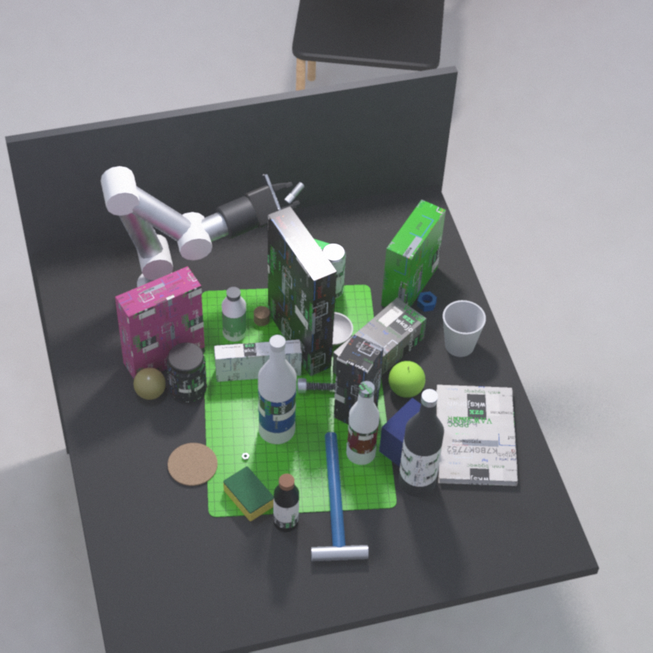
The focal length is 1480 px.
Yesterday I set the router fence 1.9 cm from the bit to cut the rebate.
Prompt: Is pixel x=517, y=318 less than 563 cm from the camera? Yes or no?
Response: yes

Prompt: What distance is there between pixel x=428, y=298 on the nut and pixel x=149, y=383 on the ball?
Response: 66 cm

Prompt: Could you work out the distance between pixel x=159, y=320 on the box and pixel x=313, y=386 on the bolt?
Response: 36 cm

